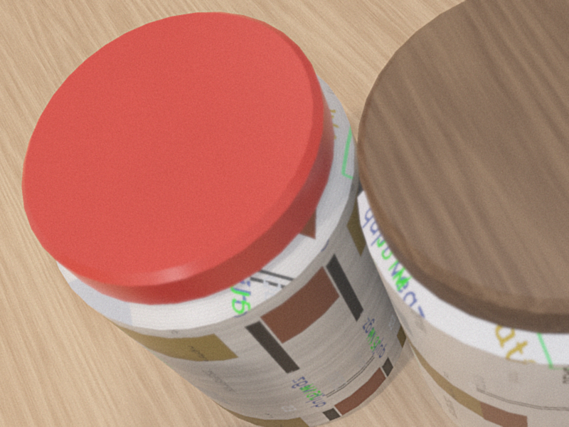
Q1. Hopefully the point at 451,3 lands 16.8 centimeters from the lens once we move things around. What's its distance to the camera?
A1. 33.6 centimeters

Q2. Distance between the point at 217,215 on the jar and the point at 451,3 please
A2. 20.9 centimeters

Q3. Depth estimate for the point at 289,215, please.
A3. 16.9 centimeters

